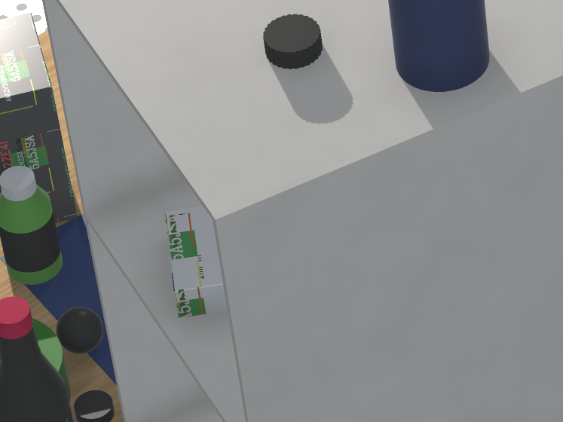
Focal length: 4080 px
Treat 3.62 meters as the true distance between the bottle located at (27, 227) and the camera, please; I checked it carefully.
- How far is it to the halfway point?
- 1.81 meters
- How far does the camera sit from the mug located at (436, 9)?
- 2.95 meters
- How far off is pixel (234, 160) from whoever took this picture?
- 2.98 meters
